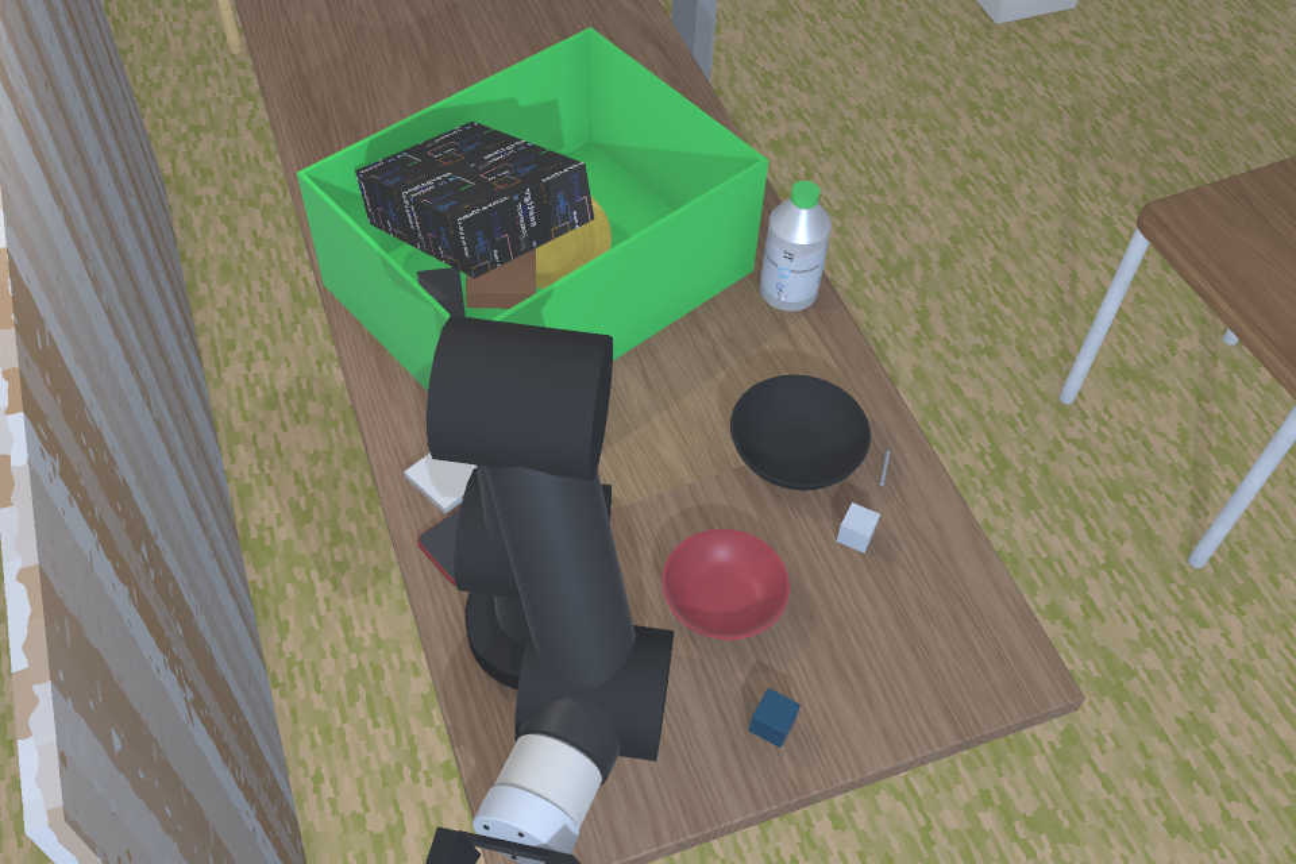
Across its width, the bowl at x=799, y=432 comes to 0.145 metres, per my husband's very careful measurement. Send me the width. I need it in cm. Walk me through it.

True span ≈ 14.5 cm (given)
There's nothing to calculate: the width is 14.5 cm.
